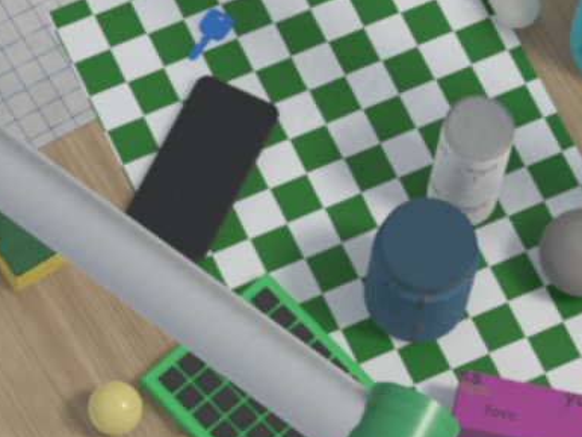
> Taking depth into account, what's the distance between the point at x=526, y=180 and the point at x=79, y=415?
1.3 ft
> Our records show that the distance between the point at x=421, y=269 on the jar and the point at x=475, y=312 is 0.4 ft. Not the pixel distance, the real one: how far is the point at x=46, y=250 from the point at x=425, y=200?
1 ft
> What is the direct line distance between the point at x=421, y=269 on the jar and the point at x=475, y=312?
0.4 ft
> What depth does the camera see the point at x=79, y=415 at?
9.2 ft
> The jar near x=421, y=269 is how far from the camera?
9 ft
